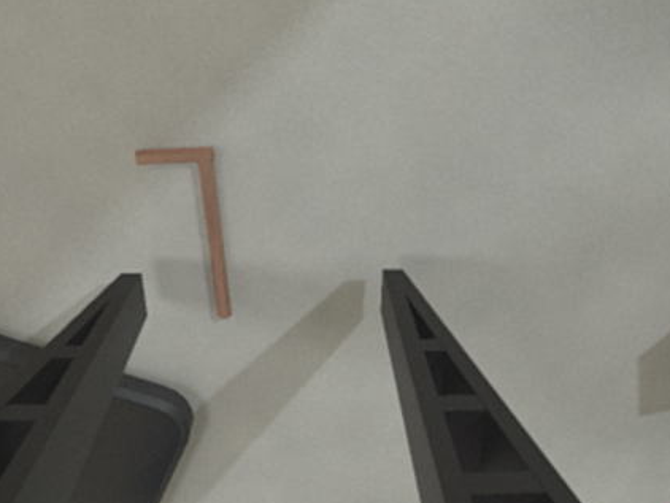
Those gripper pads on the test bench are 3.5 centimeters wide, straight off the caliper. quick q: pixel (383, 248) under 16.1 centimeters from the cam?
Yes

